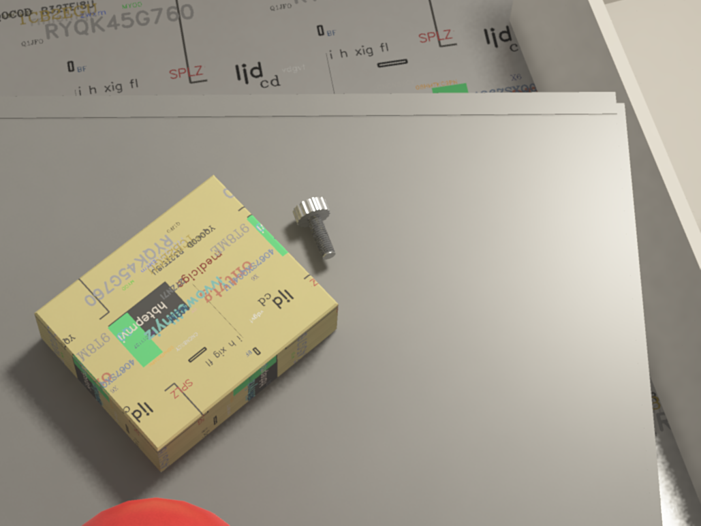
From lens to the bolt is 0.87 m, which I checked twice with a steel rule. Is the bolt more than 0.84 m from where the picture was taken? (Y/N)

Y

